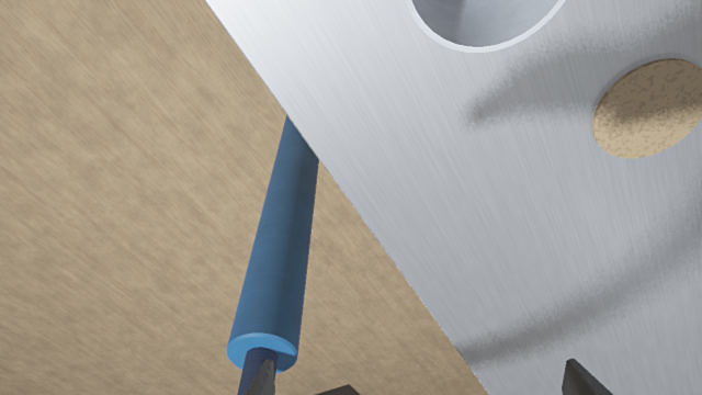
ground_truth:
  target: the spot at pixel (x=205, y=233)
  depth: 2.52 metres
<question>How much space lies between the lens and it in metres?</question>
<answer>2.52 metres.</answer>
